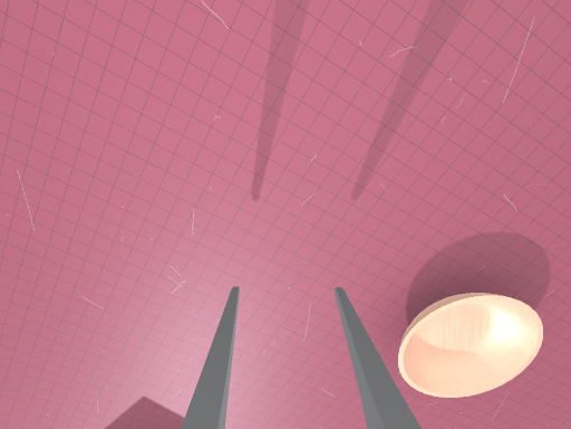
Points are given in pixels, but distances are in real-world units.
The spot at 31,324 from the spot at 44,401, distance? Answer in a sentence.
Going straight from the spot at 31,324 to the spot at 44,401 covers 77 millimetres.
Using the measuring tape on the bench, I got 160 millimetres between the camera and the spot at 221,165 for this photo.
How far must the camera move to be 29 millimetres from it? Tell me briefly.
Going by the figure you gave, it's 131 millimetres.
